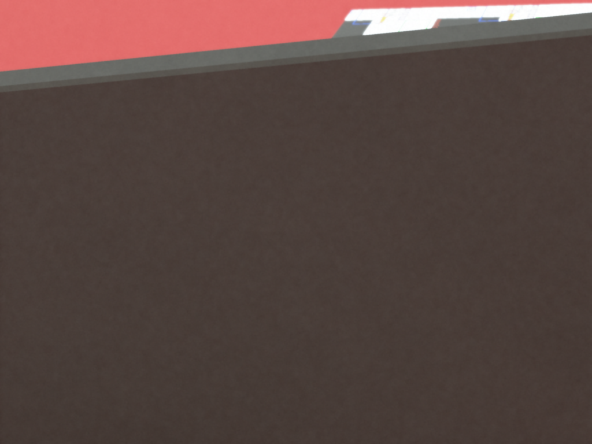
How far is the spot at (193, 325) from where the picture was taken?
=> Estimated at 33.9 centimetres.
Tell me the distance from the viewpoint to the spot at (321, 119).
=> Maybe 28.6 centimetres.
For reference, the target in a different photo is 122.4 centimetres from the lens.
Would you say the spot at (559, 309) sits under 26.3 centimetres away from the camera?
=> no
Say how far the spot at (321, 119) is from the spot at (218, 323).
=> About 7.6 centimetres.
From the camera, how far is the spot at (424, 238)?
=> Looks like 30.8 centimetres.
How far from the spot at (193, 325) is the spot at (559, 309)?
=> ~9.6 centimetres
